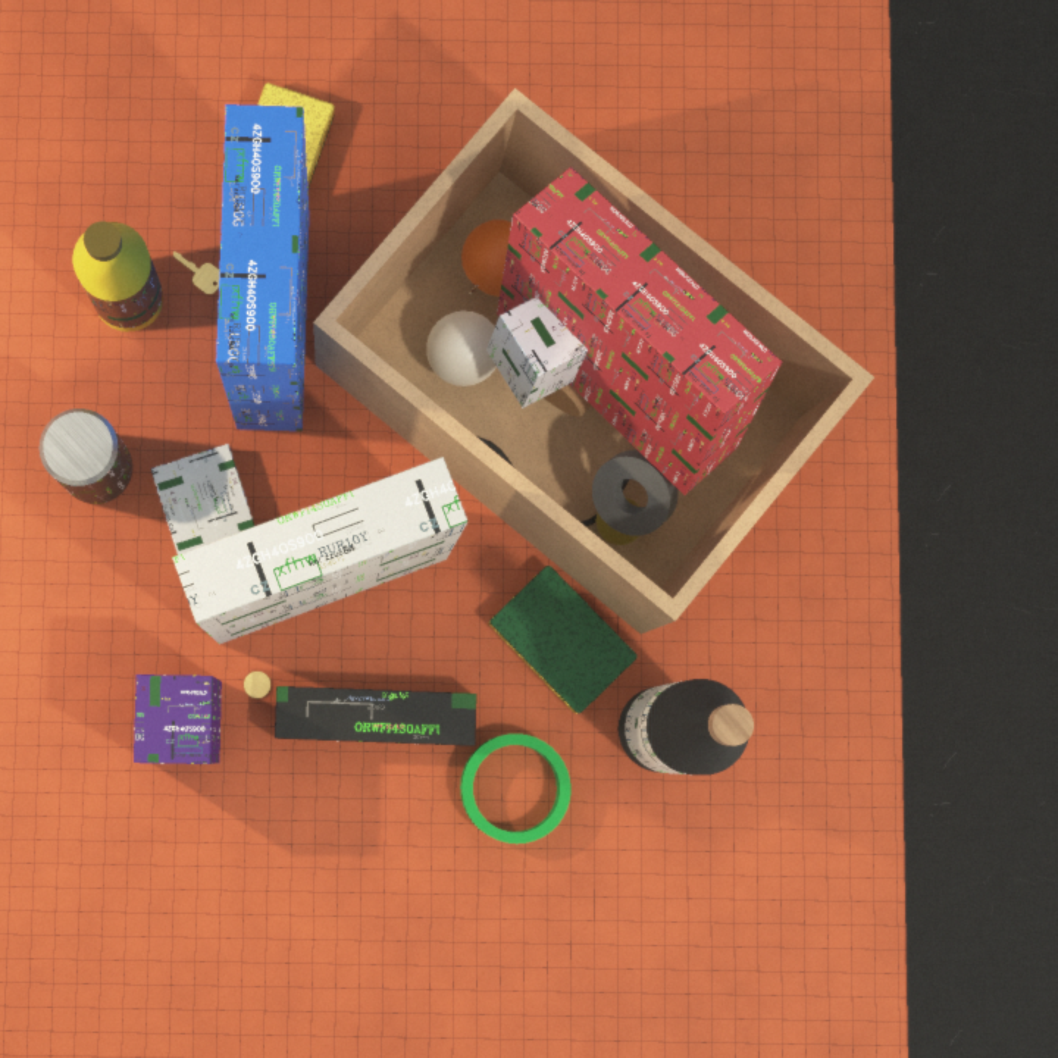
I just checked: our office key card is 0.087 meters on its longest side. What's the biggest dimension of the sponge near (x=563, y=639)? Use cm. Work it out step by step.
Distance ≈ 161.9 cm
Endpoints: (517, 593), (607, 686)
Apparent span = √((607 − 517)² + (686 − 593)²) = 129 px
Focal length ≈ 1840 px
Physical span = distance × apparent span / focal length = 161.9 × 129 / 1840 = 11.4 cm
